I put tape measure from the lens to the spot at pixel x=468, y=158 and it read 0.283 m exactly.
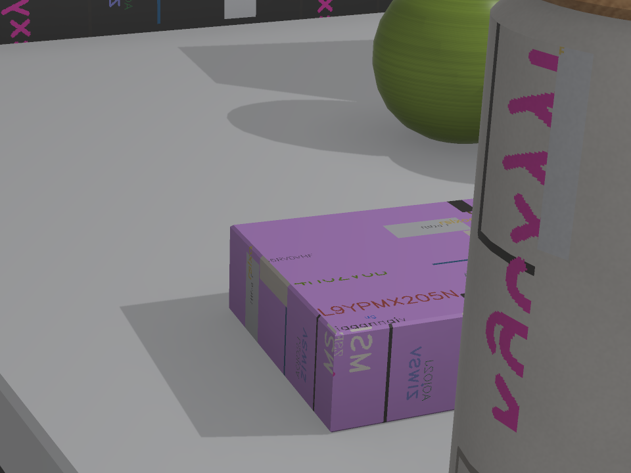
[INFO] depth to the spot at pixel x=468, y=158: 0.283 m
